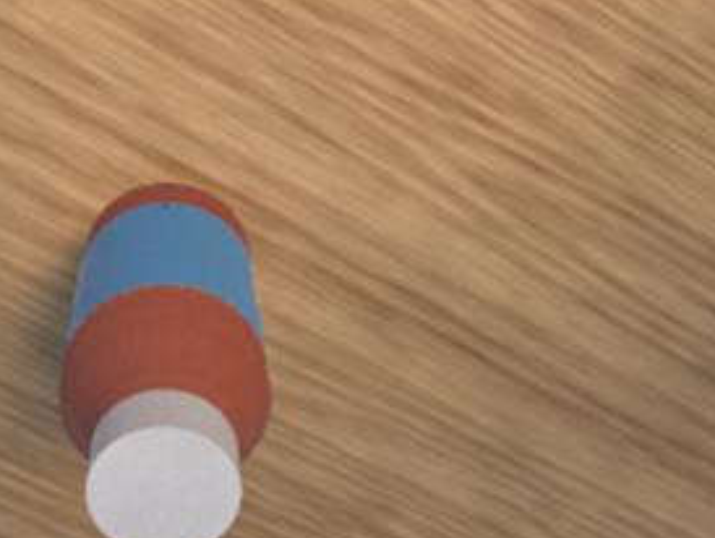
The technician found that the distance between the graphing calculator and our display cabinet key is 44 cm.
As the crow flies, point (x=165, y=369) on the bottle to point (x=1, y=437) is 12.6 cm.
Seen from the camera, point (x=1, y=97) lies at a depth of 27.6 cm.
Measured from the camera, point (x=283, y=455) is 33.8 cm away.
